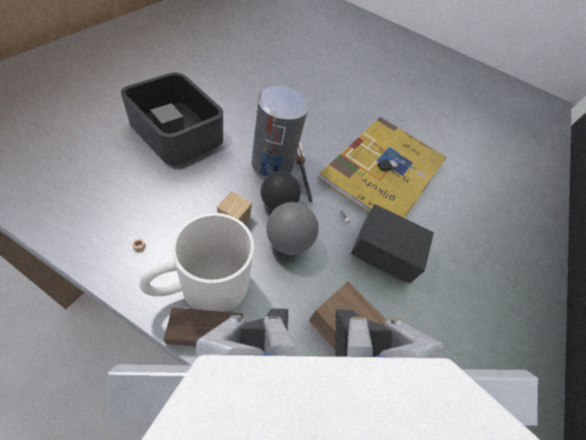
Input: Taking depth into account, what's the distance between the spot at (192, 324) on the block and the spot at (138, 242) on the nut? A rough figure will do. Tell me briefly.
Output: ~5 in
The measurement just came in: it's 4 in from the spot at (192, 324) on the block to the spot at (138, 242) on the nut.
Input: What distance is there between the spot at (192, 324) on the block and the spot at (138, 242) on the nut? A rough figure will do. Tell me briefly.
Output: 4 in
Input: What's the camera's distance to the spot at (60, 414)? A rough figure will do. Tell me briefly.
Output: 27 in.
